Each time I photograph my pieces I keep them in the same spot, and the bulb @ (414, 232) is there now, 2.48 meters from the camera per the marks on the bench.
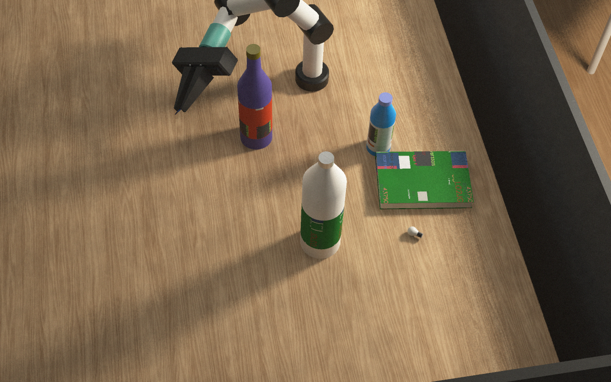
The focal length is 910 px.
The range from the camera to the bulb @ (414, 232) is 2.48 meters.
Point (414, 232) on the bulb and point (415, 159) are 0.24 meters apart.
